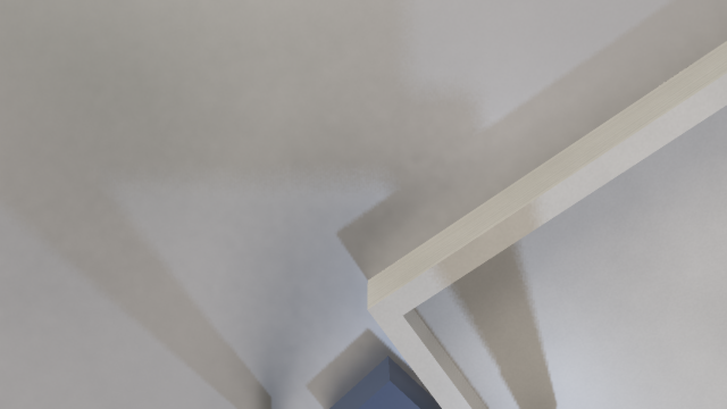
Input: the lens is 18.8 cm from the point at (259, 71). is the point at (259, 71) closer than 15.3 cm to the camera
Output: no
